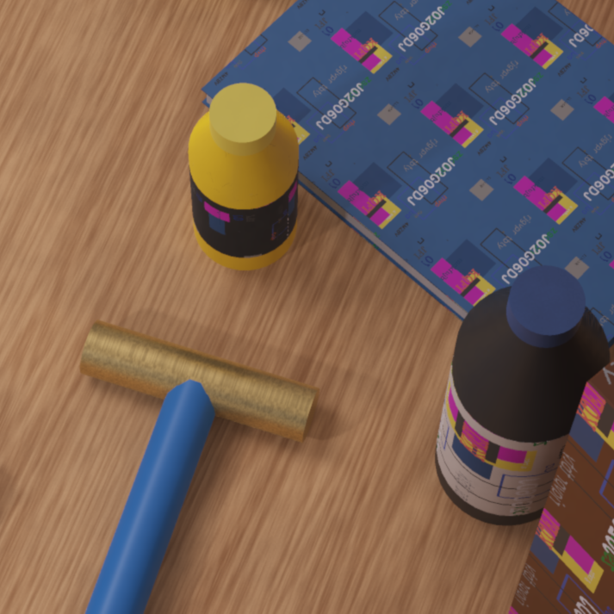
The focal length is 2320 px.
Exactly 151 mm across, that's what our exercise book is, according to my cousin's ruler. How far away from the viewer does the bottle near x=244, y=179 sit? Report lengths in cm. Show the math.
True size ≈ 4.9 cm
Edges: (189, 176), (297, 176)
Size in the image = 297 - 189 = 108 px
Distance from the camera = focal length × true size / size in the image = 2320 × 4.9 / 108 = 105.3 cm
